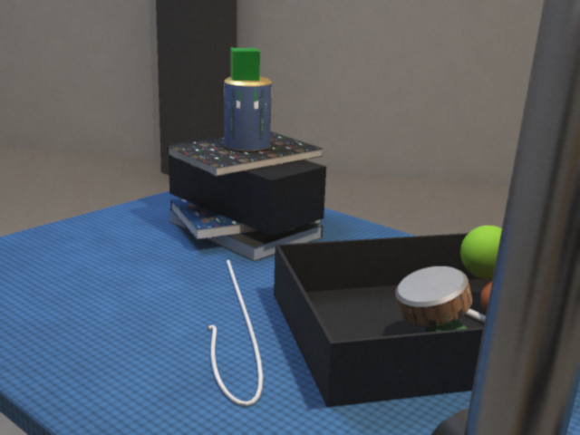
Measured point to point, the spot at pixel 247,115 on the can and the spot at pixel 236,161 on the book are 80 millimeters apart.
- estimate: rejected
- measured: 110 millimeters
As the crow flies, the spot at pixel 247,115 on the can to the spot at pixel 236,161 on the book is 110 millimeters.
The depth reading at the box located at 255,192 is 1451 millimeters.
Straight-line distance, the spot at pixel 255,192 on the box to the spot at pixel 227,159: 90 millimeters.
